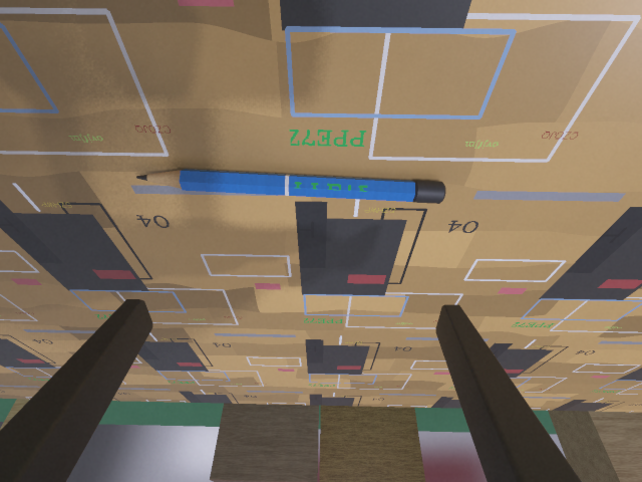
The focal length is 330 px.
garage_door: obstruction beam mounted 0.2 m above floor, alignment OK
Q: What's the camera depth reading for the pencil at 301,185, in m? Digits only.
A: 0.144
